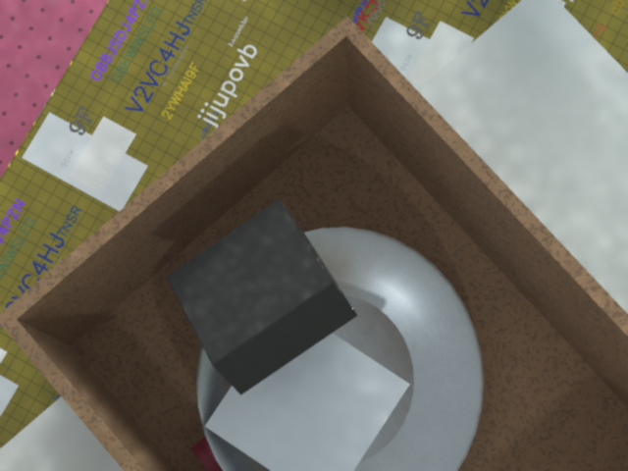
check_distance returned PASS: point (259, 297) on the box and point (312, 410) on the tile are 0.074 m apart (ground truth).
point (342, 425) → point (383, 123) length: 0.167 m
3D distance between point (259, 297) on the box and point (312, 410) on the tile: 0.074 m
